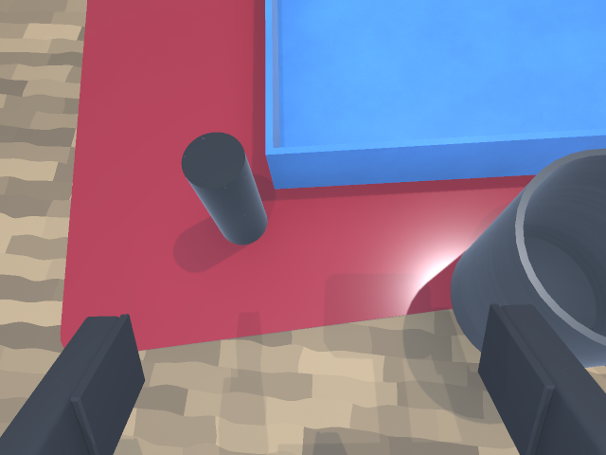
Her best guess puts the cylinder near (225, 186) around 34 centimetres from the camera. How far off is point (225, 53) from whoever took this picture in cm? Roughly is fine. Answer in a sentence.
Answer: The distance between the lens and point (225, 53) is 34 centimetres.
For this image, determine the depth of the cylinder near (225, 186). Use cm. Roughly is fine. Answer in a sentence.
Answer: The camera is separated from the cylinder near (225, 186) by 21 centimetres.
